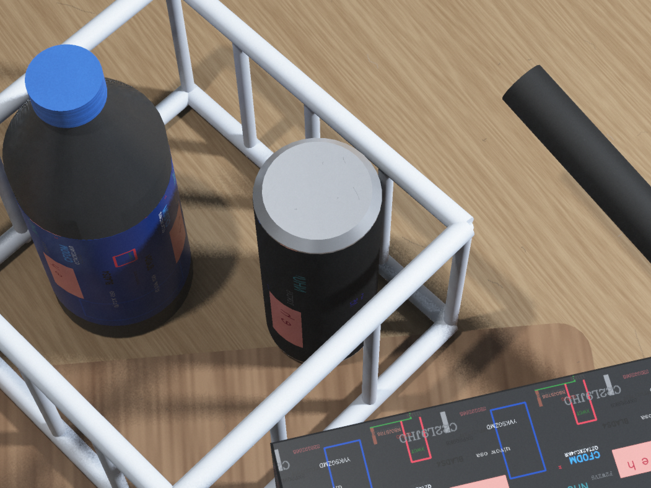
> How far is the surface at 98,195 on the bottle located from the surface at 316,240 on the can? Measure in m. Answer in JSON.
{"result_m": 0.09}
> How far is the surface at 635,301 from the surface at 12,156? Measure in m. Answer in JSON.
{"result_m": 0.31}
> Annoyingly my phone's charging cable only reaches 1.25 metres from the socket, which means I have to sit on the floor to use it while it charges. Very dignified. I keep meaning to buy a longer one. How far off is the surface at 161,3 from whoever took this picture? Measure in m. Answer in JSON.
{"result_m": 0.848}
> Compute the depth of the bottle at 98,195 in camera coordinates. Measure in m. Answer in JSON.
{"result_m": 0.644}
